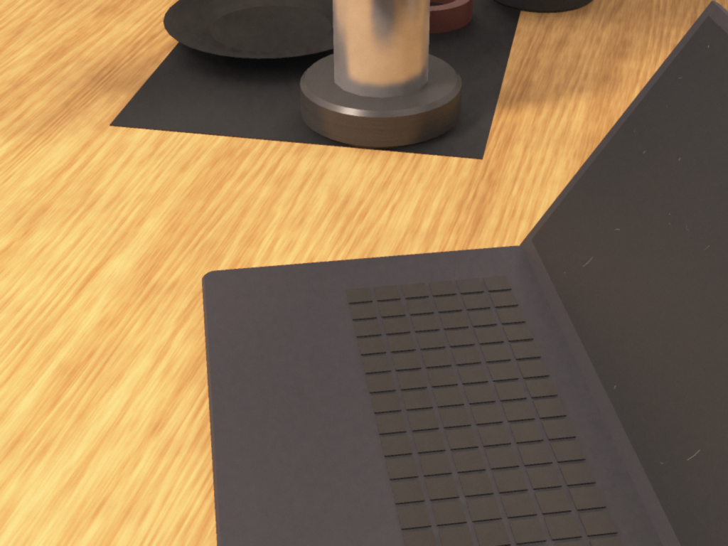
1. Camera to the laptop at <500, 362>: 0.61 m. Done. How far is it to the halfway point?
0.305 m.
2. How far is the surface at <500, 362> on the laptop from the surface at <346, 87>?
About 0.29 m.
